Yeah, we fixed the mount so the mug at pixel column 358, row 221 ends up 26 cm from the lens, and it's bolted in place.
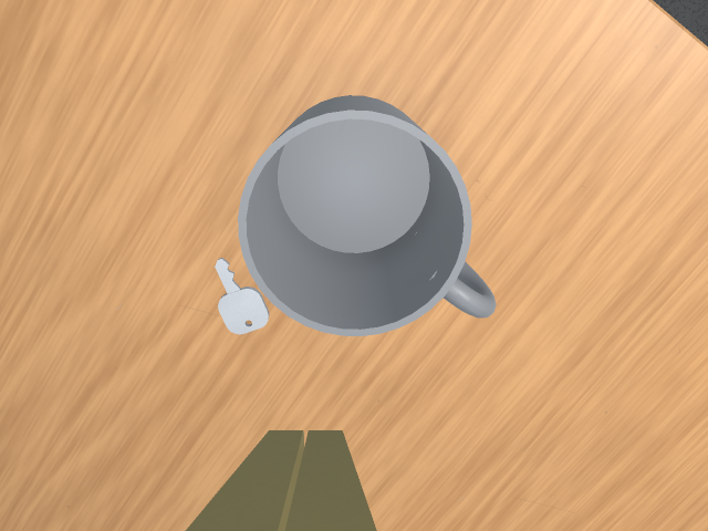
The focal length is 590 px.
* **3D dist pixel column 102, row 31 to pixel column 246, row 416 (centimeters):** 19
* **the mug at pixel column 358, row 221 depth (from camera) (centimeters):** 26
